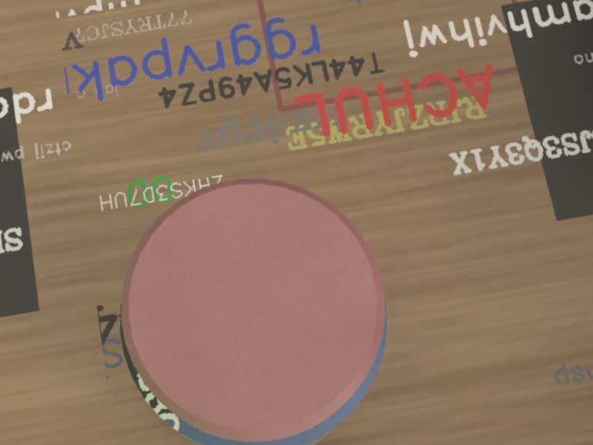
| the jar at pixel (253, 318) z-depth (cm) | 23.4 |
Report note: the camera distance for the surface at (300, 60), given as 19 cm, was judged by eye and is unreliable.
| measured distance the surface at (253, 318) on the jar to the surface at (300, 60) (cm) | 19.9 |
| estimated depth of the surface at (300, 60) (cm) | 41.4 |
